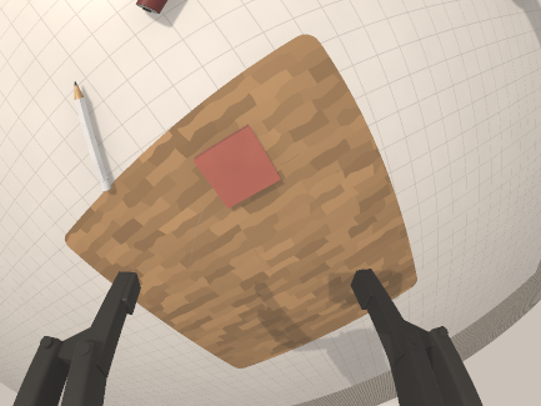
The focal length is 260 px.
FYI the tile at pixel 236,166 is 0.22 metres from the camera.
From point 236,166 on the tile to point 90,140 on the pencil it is 0.13 metres.
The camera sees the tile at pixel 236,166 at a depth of 0.22 metres.
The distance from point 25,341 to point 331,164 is 0.65 metres.
